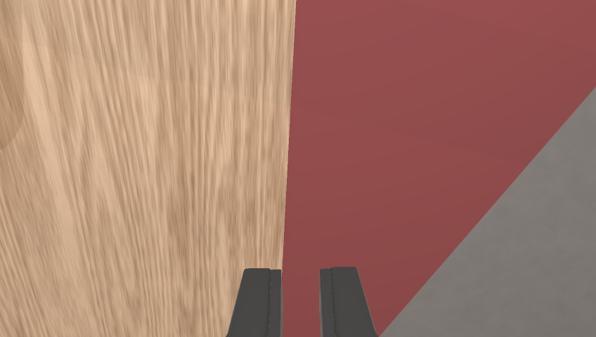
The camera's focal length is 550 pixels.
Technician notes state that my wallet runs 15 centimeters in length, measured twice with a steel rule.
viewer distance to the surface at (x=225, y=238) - 31.5 centimeters
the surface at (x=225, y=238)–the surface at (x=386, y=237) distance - 9.4 centimeters
